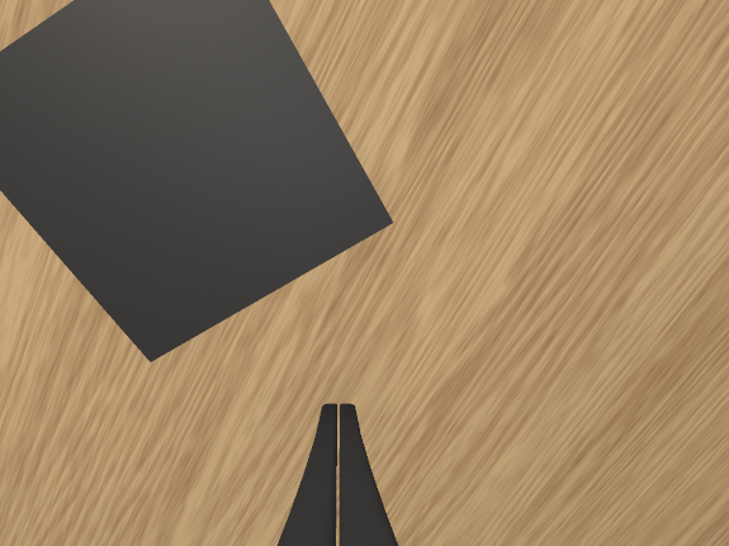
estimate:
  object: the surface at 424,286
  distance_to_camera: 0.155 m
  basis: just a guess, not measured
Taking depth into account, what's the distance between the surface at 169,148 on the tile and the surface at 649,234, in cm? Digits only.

13.8

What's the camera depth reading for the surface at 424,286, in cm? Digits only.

13.3

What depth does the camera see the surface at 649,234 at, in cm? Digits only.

13.3

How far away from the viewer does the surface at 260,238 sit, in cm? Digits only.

12

